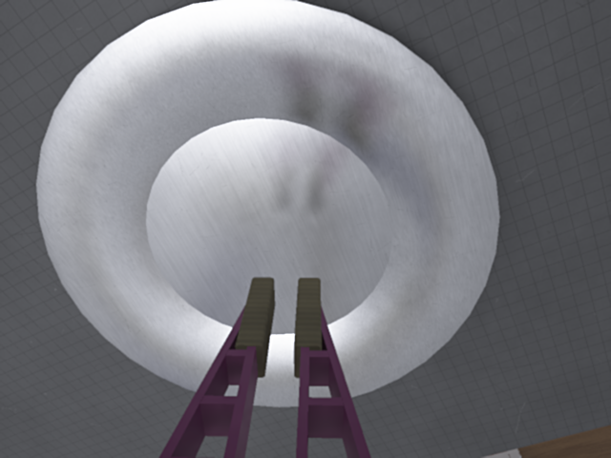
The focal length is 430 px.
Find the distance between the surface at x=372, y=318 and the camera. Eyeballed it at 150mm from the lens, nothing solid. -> ~228mm
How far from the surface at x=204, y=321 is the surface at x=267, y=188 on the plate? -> ~89mm
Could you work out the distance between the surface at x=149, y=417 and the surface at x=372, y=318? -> ~171mm
